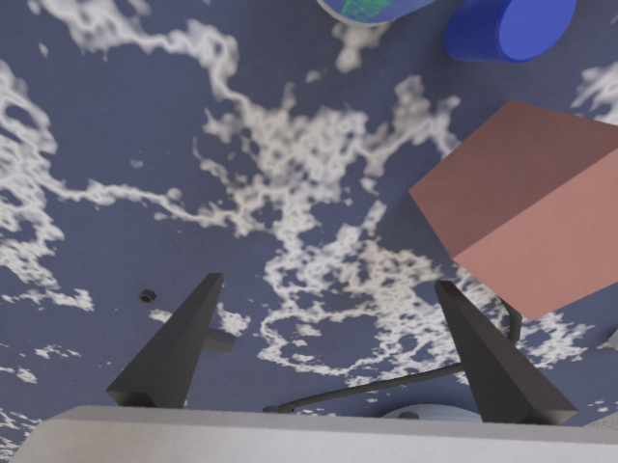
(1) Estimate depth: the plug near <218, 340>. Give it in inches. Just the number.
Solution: 8.3
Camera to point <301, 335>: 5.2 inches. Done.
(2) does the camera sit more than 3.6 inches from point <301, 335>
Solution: Yes.
